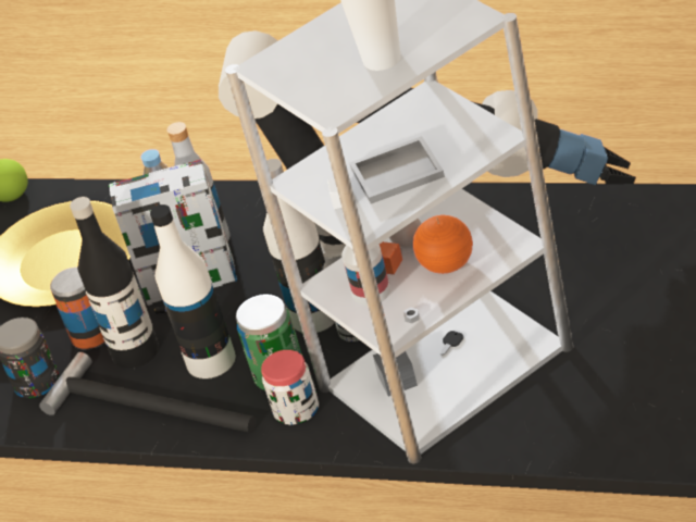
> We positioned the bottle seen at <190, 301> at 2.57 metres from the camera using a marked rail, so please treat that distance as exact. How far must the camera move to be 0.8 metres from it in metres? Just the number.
1.77
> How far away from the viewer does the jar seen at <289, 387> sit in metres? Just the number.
2.51
